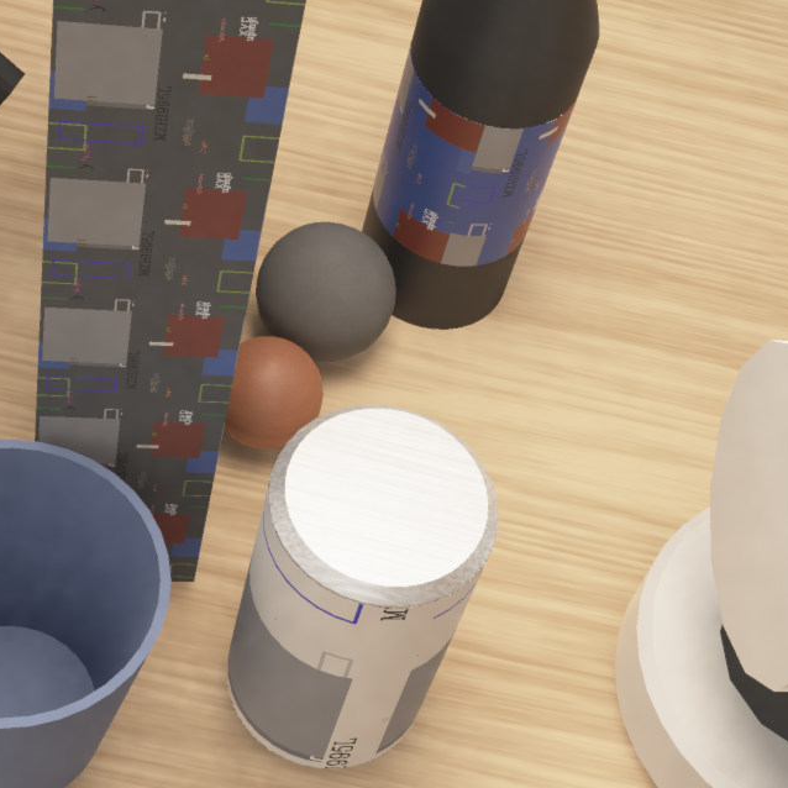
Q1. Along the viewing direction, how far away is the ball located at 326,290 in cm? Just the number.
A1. 66.2

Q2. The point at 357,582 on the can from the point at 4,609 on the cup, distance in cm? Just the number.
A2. 15.1

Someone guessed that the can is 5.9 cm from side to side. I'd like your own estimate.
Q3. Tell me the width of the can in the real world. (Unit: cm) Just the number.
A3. 6.4

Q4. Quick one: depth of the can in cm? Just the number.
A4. 51.3

